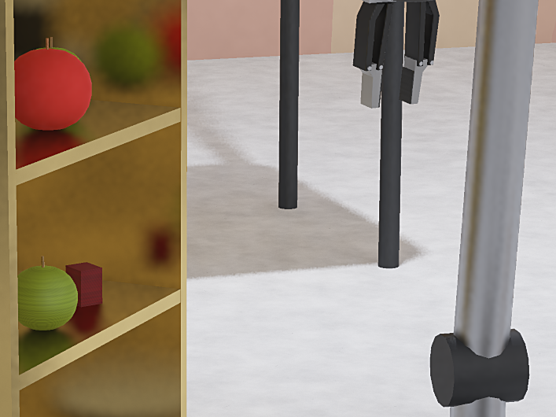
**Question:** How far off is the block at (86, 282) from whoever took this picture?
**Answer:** Around 7.7 ft.

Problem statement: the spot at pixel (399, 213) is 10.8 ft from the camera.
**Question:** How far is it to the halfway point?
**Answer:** 5.4 ft.

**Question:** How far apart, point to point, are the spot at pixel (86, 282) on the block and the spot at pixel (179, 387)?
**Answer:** Around 0.5 ft.

